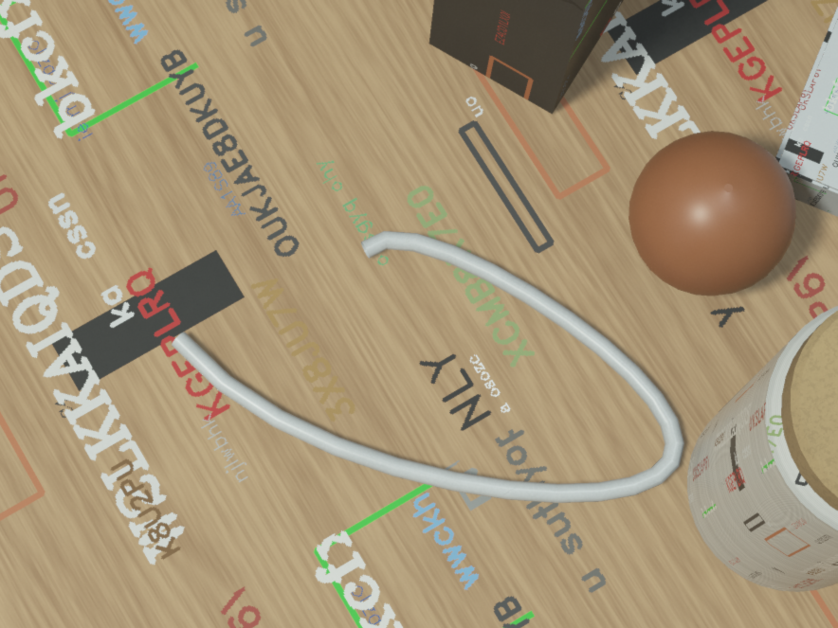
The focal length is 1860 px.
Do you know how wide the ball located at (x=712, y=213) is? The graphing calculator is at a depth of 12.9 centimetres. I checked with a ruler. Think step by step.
Depth: about 63.1 cm
Edges: (630, 207), (794, 219)
Span in pixels = sqrt((794 - 630)^2 + (219 - 207)^2) = 164 px
Actual span = depth * span in pixels / focal length = 63.1 * 164 / 1860 = 5.6 cm
